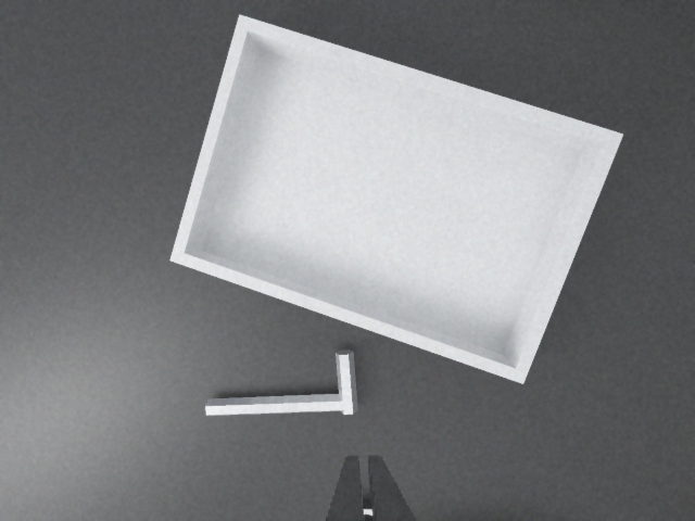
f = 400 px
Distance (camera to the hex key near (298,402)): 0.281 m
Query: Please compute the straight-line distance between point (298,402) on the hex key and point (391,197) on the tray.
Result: 0.155 m
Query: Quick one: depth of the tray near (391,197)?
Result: 0.269 m
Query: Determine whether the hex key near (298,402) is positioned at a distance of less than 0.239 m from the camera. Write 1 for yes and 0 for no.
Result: 0
